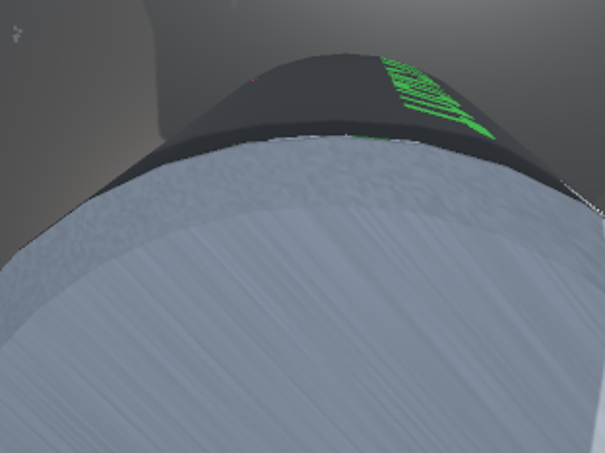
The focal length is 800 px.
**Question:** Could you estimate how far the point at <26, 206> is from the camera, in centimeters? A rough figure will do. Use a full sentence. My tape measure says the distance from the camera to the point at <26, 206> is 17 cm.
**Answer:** In camera coordinates, the point at <26, 206> has a depth of 17 cm.

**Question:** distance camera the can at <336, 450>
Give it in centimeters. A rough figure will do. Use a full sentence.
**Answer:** The depth of the can at <336, 450> is 6 cm.

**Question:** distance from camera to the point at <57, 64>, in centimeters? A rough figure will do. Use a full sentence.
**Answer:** In camera coordinates, the point at <57, 64> has a depth of 16 cm.

